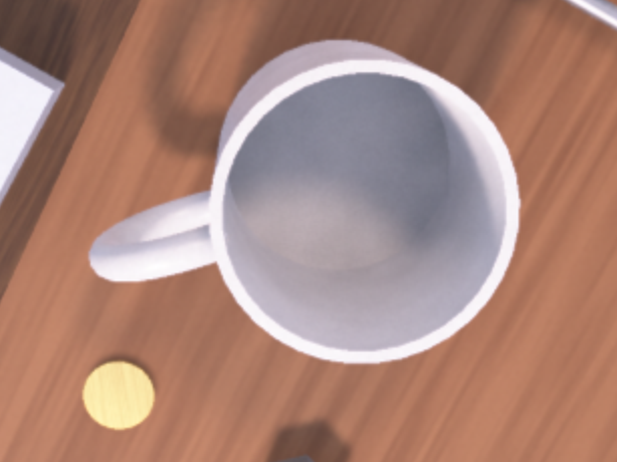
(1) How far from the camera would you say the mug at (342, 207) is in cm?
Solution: About 35.8 cm
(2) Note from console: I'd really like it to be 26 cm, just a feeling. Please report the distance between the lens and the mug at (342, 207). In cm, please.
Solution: About 35.8 cm
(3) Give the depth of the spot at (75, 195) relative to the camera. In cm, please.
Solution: About 35.7 cm
